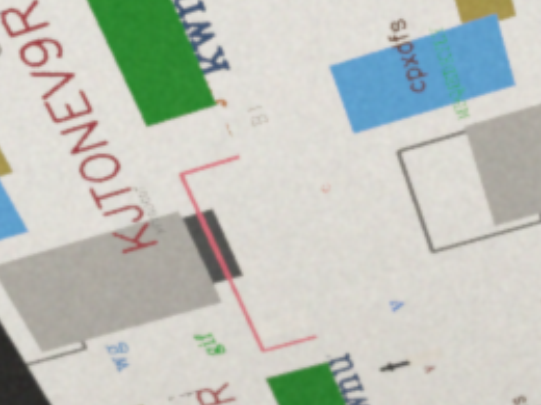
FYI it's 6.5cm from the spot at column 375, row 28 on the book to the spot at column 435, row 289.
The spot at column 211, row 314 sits 26.5cm from the camera.
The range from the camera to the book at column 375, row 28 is 22.6cm.
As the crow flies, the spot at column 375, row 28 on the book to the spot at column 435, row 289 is 6.5cm.
